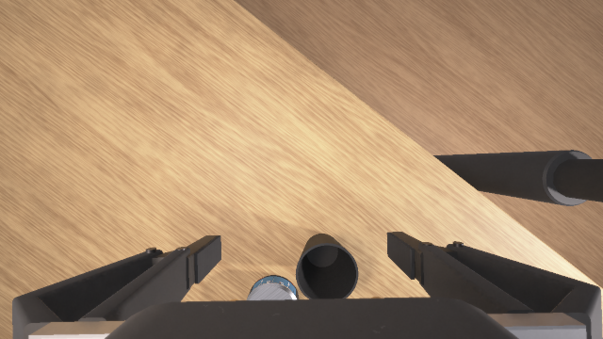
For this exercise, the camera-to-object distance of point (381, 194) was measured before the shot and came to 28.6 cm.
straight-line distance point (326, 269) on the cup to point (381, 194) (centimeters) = 11
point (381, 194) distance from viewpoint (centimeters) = 28.6
